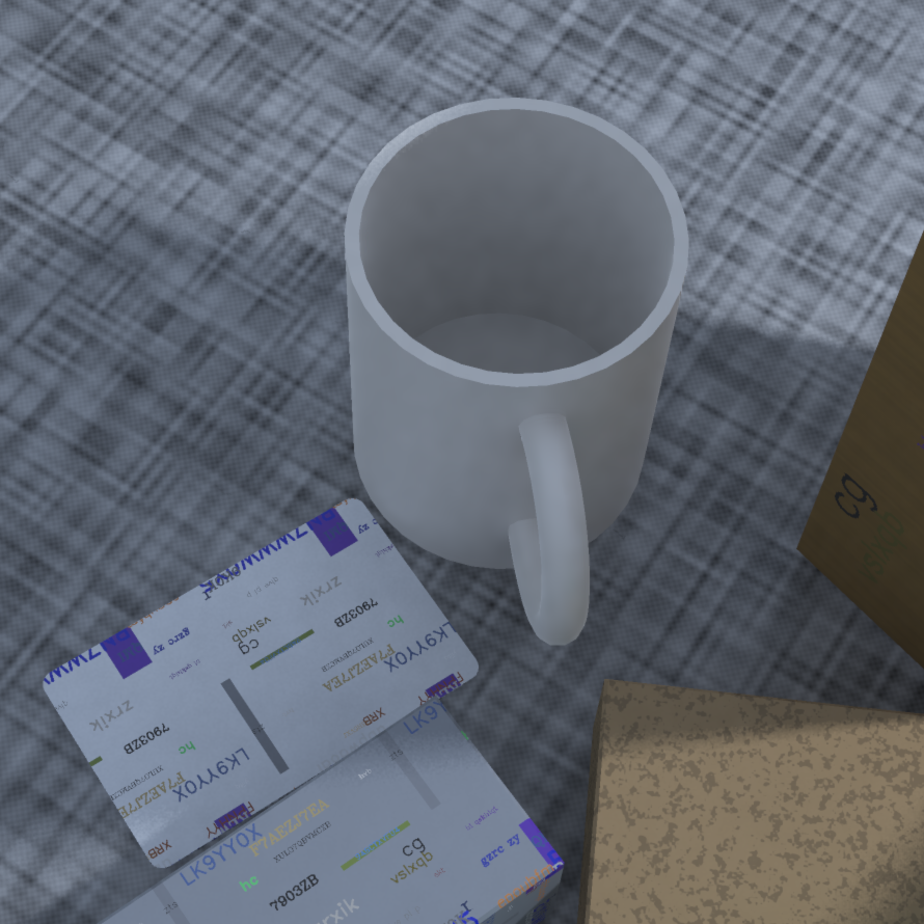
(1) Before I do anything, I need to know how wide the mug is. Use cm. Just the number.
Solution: 6.9
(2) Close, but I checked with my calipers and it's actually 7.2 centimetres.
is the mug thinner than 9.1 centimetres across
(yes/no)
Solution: Yes
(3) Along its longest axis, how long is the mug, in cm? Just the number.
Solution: 11.6
